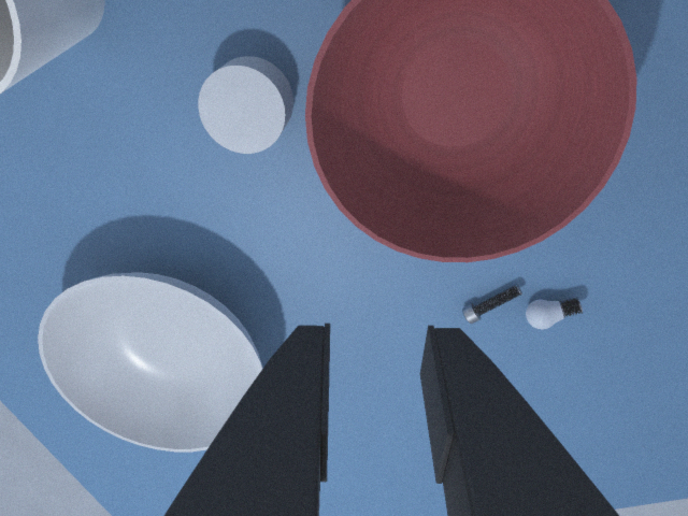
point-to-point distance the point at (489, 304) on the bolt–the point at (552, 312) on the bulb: 3.9cm.
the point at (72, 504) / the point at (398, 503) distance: 201.3cm.
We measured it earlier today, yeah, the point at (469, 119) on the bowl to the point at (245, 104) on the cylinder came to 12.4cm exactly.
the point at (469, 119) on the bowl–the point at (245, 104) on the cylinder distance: 12.4cm.
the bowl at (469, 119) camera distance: 30.7cm.
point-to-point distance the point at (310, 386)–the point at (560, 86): 24.3cm.
